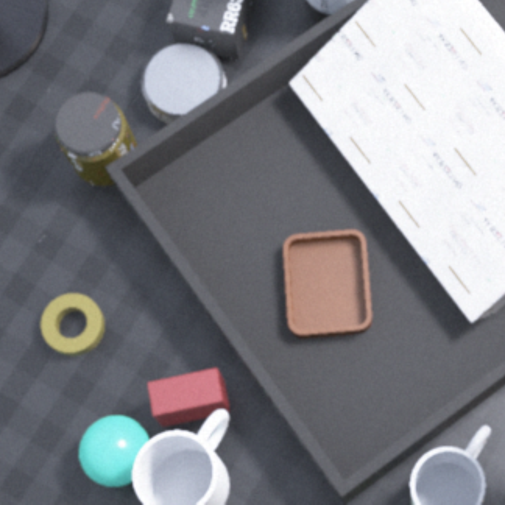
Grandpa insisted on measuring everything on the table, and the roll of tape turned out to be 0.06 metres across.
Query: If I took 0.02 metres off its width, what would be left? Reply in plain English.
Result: That comes to 0.04 metres.
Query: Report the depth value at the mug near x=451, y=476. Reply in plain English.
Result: The camera sees the mug near x=451, y=476 at a depth of 1.68 metres.
